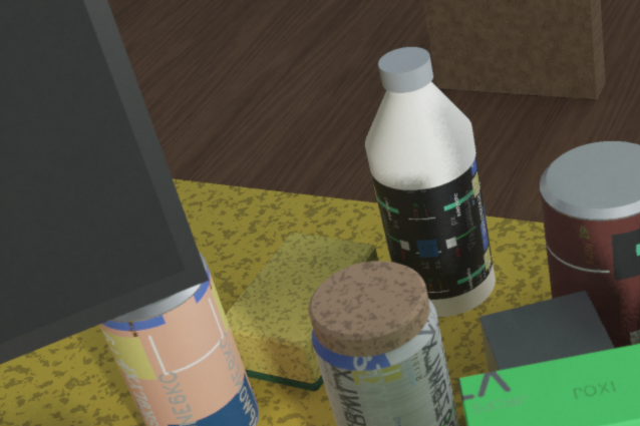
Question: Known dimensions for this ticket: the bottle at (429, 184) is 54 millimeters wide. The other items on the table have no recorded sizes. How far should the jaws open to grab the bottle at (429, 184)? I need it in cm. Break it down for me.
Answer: Actual size = 5.4 cm, as given
There's nothing to calculate: the width is 5.4 cm.
